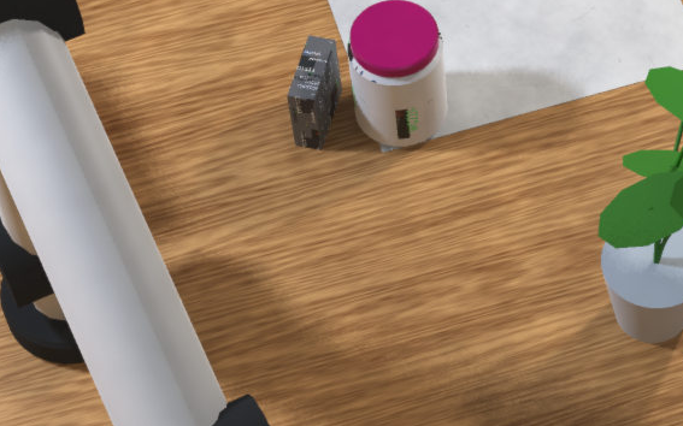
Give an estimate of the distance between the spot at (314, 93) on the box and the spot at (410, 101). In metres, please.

0.09

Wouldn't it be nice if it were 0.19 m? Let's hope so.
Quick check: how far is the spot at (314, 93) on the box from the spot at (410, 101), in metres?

0.09

